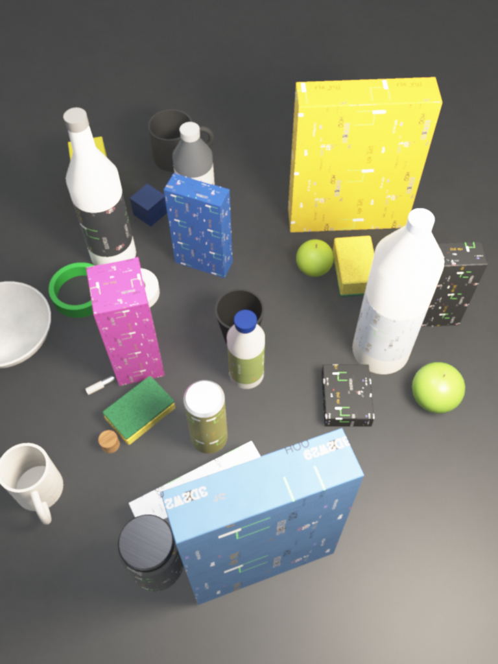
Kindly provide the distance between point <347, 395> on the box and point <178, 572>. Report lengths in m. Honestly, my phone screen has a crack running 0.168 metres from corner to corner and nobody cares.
0.34

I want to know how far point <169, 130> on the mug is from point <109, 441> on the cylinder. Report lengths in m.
0.614

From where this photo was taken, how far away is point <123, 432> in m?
1.003

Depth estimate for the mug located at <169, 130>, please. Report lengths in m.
1.307

